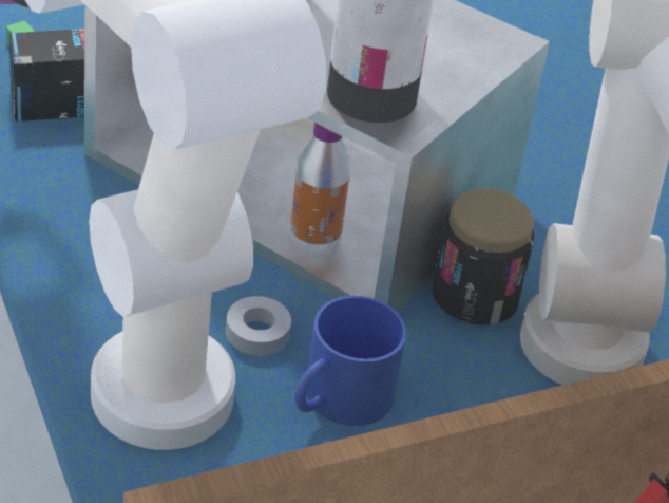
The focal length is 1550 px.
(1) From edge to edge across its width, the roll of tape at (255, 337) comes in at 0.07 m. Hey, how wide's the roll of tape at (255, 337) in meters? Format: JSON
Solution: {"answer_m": 0.07}
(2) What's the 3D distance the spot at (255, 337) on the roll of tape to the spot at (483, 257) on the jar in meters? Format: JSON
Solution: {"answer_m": 0.26}
